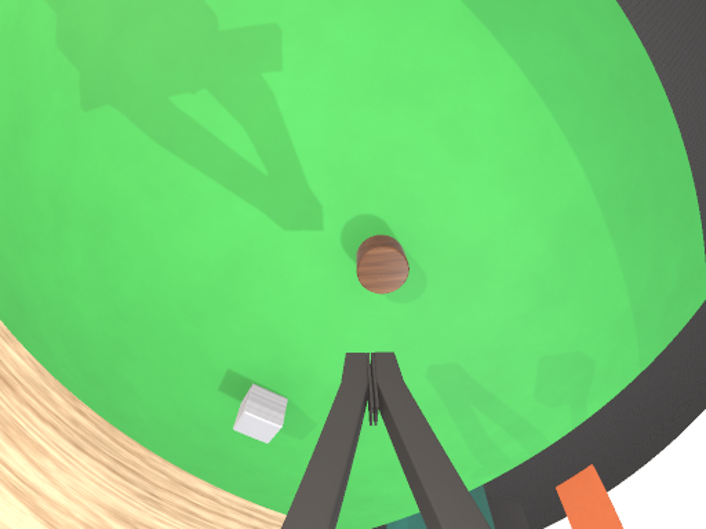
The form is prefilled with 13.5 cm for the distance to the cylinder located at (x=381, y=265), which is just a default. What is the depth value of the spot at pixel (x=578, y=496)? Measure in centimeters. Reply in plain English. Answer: 151.8 cm or so.
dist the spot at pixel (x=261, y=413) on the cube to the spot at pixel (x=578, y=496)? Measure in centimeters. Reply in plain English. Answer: Around 279.2 cm, point to point.
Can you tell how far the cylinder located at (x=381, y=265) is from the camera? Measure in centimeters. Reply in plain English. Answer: The camera is 18.1 cm from the cylinder located at (x=381, y=265).
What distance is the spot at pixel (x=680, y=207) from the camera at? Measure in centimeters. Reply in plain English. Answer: Looks like 18.1 cm.
